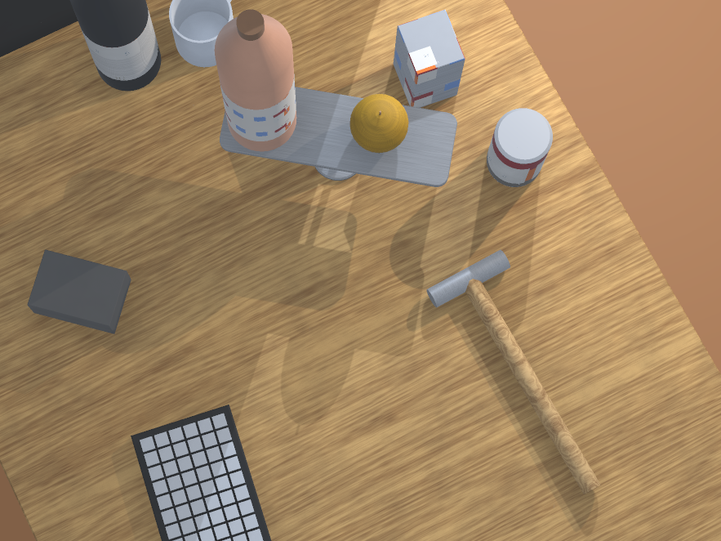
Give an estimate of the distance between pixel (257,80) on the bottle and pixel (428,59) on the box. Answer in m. approx 0.31 m
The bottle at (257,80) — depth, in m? Somewhere near 1.74 m.
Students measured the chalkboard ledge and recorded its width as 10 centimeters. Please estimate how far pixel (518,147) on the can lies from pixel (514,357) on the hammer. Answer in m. Estimated: 0.27 m.
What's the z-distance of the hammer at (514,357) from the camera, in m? Roughly 2 m.
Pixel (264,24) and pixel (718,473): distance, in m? I'd say 0.82 m.
